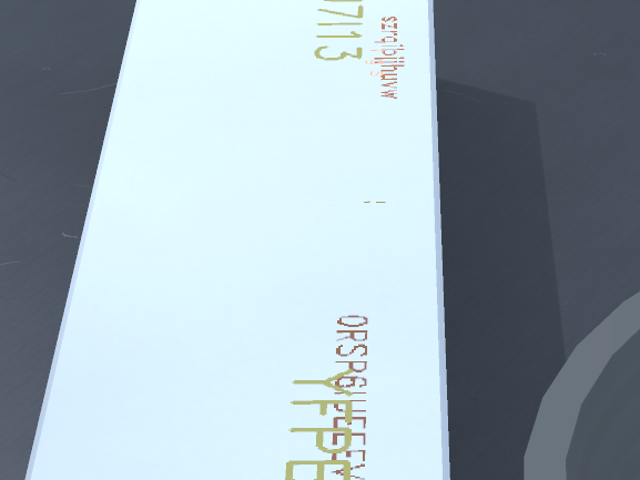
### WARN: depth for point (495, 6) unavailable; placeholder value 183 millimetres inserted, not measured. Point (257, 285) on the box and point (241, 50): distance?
My estimate is 66 millimetres.

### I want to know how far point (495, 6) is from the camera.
Somewhere near 444 millimetres.

